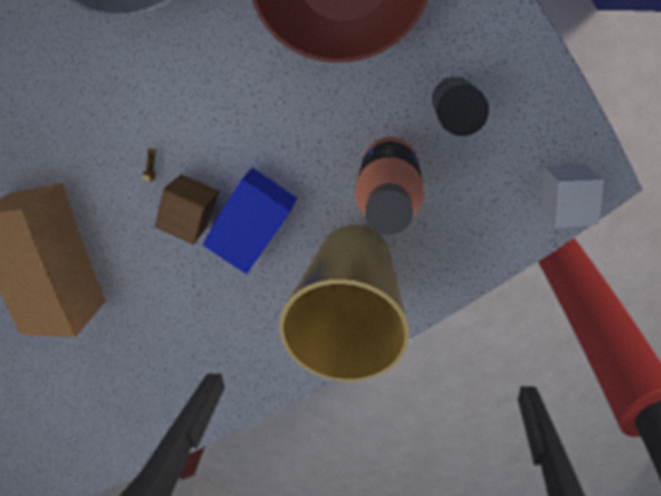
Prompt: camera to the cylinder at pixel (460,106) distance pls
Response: 29.9 cm

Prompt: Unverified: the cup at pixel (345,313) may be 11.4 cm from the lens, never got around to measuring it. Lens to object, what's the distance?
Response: 39.8 cm

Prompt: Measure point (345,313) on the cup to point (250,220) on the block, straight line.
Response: 11.2 cm

